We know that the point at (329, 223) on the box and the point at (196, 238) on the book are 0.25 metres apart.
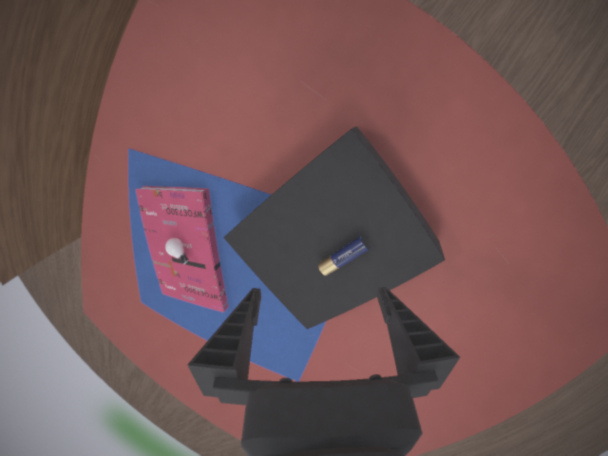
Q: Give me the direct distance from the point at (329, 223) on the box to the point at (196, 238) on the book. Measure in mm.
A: 250
